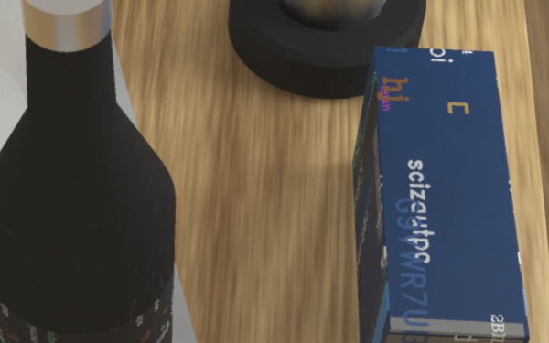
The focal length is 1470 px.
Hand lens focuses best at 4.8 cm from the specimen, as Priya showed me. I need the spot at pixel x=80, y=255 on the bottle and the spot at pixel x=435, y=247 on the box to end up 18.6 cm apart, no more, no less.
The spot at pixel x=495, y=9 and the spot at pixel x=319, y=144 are 15.9 cm apart.
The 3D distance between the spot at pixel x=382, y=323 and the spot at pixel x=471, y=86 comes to 14.1 cm.
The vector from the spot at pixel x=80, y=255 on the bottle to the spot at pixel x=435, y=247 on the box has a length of 20.3 cm.
